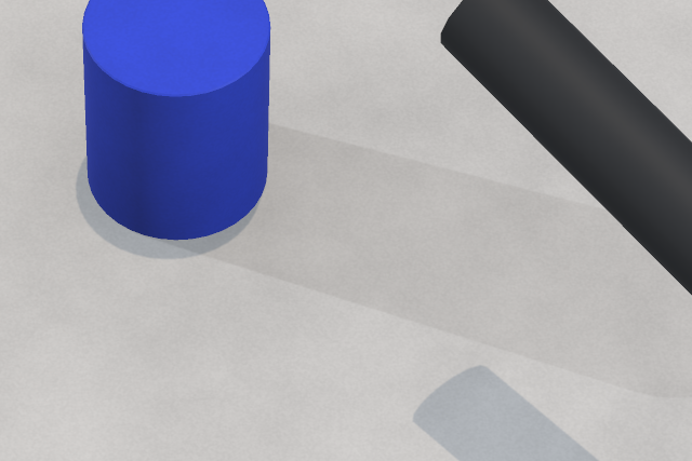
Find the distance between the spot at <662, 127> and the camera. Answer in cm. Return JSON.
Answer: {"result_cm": 77}
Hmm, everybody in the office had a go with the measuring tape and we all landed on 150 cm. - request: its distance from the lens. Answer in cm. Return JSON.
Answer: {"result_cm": 150}
